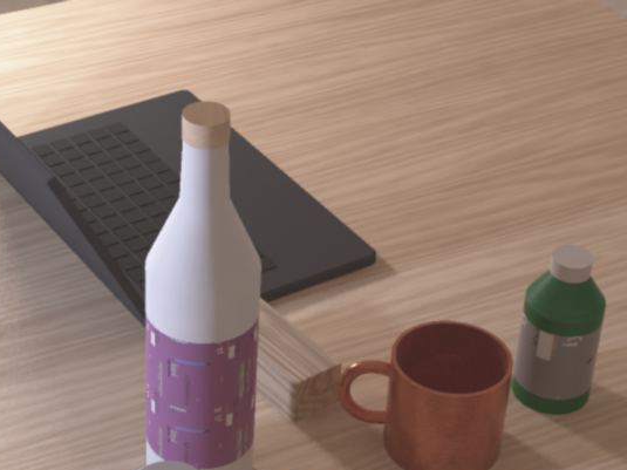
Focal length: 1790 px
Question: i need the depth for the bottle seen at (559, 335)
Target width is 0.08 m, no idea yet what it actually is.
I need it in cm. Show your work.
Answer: Real size ≈ 5.9 cm
Edge pixels: (520, 322), (600, 336)
Apparent size = √((600 - 520)² + (336 - 322)²) = 81 px
Depth = focal length × real size / apparent size = 1790 × 5.9 / 81 = 130.4 cm
